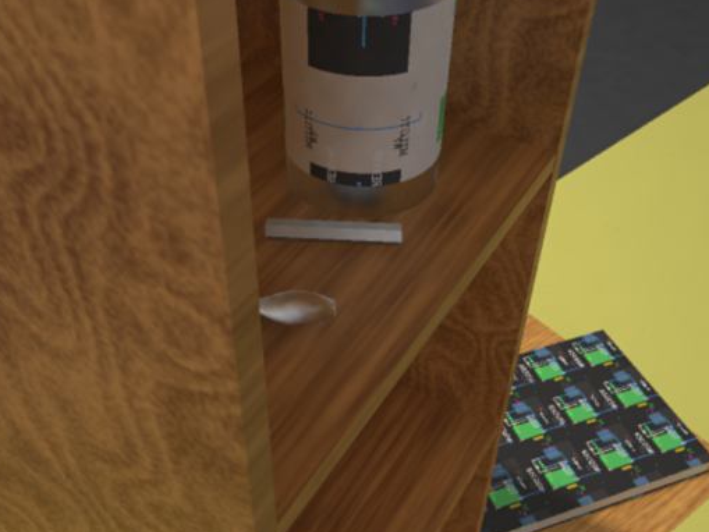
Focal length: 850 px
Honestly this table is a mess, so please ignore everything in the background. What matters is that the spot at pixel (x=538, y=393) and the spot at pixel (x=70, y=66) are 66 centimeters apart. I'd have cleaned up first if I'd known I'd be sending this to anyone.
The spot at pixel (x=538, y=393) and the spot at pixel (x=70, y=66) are 66 centimeters apart.
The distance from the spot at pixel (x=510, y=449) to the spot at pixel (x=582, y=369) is 12 centimeters.
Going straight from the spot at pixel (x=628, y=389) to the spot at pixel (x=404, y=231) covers 50 centimeters.
